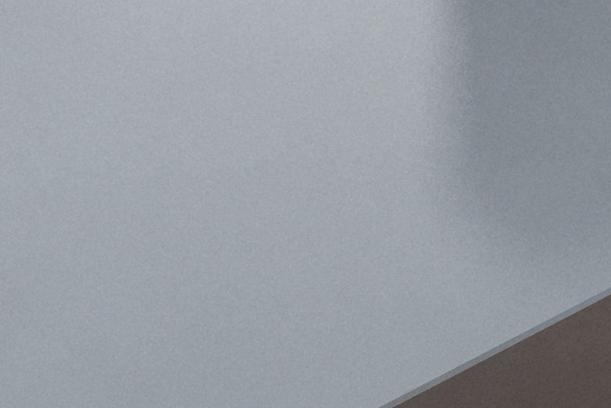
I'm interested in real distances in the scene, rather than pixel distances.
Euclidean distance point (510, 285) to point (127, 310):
6 cm
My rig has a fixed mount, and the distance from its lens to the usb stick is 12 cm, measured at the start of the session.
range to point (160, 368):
25 cm
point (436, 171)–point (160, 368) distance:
6 cm
